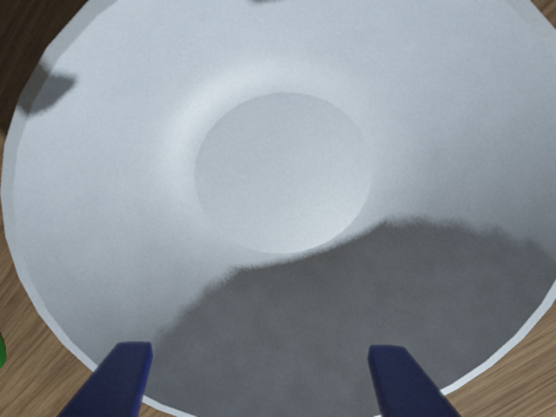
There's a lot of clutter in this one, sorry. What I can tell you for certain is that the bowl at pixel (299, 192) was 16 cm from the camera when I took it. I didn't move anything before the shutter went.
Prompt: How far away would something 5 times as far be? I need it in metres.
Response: That comes to 0.8 metres.

